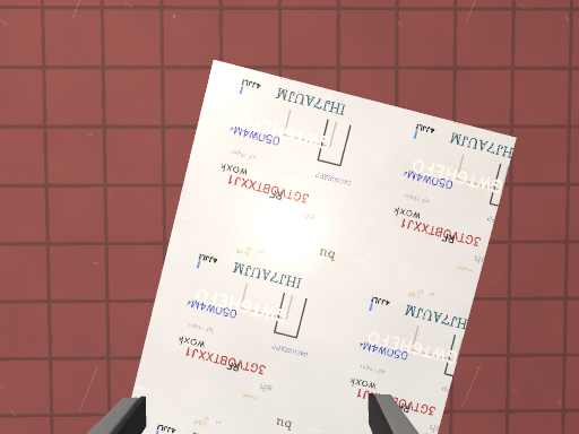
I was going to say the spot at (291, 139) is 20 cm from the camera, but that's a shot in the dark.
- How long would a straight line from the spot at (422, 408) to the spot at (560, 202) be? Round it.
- Approximately 17 cm.
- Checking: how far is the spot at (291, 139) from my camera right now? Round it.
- Approximately 29 cm.
